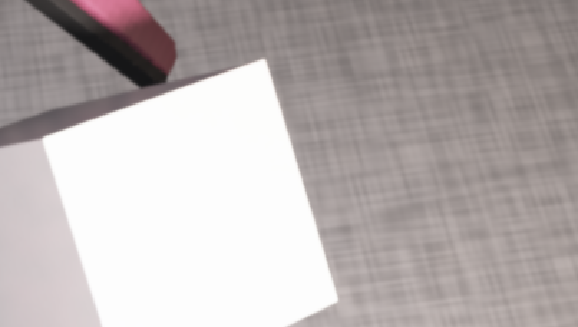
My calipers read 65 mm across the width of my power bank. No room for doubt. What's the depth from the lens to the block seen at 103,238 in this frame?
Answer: Depth: 236 mm.
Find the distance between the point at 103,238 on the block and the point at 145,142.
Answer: I'd say 15 mm.
